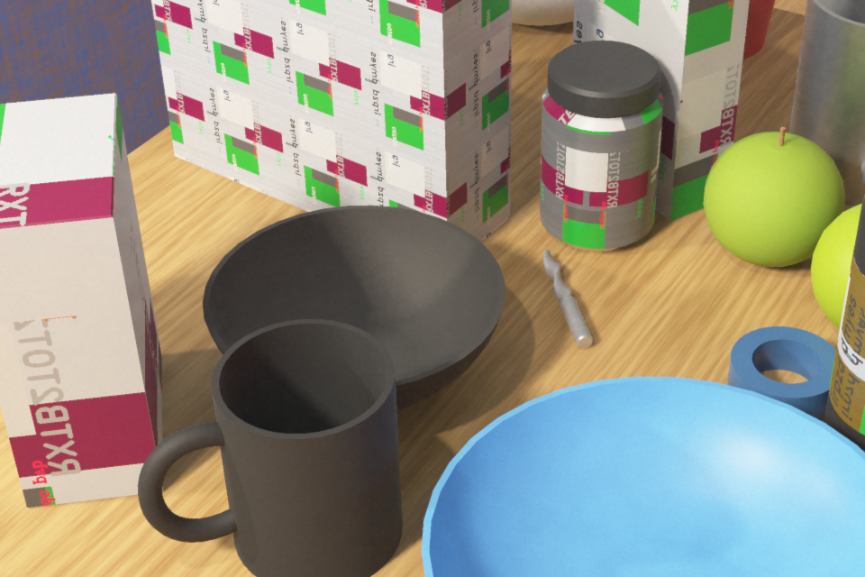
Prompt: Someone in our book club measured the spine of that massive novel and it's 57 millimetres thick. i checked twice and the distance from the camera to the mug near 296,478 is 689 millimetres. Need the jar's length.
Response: The span of the jar along its longest direction is 125 millimetres.

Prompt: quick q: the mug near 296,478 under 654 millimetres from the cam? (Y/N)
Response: N.

